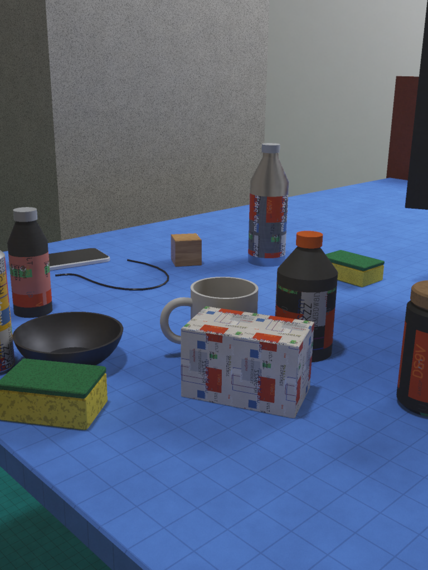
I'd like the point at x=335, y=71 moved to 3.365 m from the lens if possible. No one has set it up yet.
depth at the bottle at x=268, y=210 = 1.074 m
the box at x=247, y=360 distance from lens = 0.629 m
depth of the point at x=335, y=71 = 3.054 m
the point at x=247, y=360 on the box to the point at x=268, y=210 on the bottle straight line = 0.491 m
